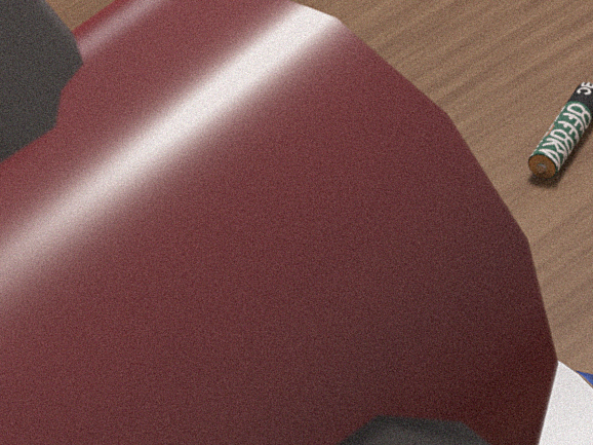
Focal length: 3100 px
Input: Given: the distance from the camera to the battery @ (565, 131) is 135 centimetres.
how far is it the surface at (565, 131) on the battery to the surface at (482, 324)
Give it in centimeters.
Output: I get 82.4 cm.
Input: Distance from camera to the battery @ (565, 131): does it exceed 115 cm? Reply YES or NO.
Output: YES
